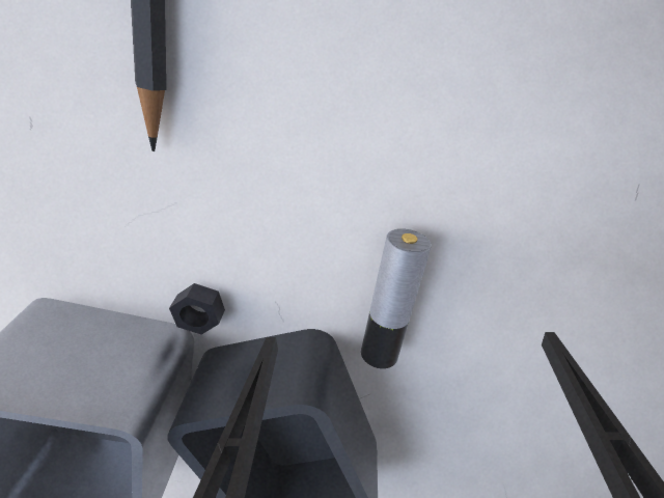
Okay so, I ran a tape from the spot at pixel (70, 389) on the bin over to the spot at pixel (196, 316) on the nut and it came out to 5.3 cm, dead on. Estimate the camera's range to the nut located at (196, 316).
Approximately 19.8 cm.
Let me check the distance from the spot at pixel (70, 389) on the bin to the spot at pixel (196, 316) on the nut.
5.3 cm.
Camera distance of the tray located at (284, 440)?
Approximately 24.8 cm.
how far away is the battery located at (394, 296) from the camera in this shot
Approximately 16.6 cm.
